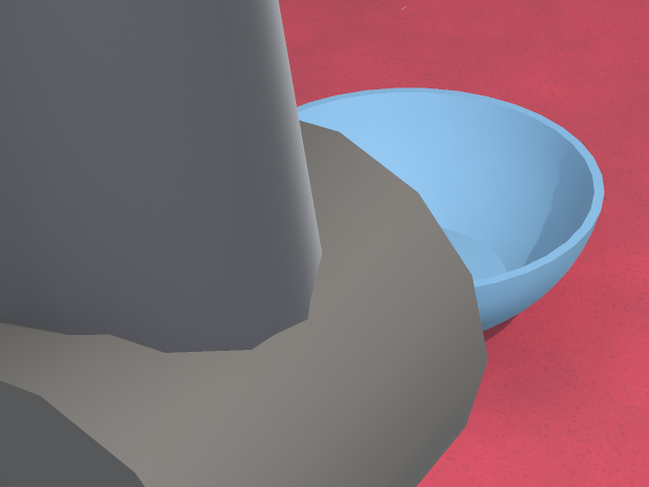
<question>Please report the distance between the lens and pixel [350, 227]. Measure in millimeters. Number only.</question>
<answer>348</answer>
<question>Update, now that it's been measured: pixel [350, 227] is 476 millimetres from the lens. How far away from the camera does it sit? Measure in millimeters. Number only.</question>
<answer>476</answer>
